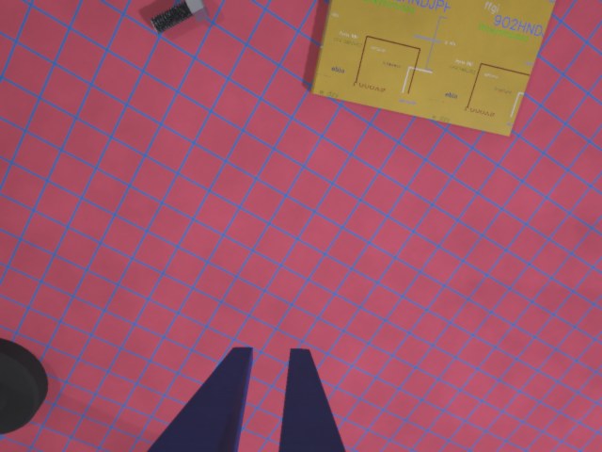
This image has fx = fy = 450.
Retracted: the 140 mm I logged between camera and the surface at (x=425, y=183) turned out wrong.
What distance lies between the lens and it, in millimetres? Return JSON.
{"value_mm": 373}
